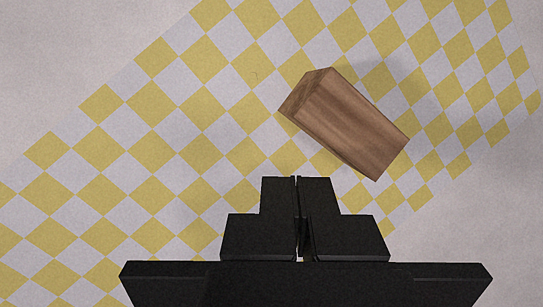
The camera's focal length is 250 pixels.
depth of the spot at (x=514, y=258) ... 25.8 centimeters.
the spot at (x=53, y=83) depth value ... 15 centimeters.
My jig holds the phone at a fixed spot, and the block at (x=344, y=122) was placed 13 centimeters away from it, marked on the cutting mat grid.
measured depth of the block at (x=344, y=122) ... 13 centimeters.
